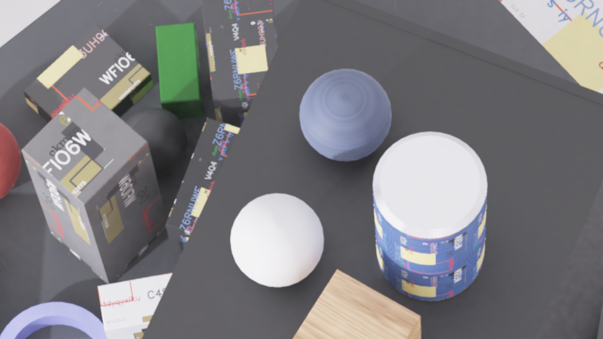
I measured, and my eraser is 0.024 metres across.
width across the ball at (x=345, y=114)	0.06 metres
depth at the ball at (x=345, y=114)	1.86 metres
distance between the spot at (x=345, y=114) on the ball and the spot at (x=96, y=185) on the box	0.53 metres
